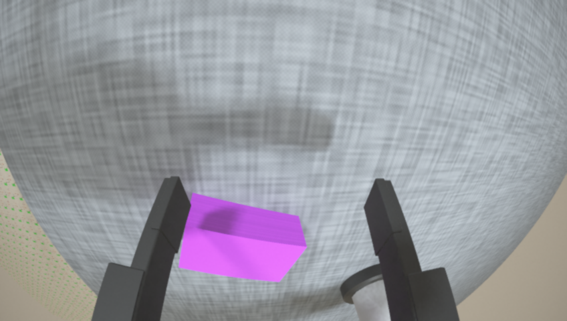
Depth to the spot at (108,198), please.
16.3 cm.

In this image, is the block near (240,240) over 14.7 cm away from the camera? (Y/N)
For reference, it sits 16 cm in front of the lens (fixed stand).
Y.

